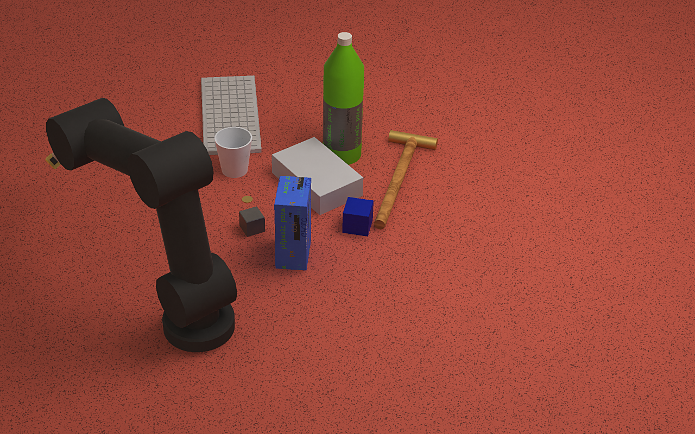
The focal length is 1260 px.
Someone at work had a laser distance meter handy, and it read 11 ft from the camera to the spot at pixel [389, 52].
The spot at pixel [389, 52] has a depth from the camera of 11 ft.
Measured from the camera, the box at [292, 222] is 8.5 ft away.
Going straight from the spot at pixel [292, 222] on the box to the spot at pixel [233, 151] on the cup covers 1.1 ft.
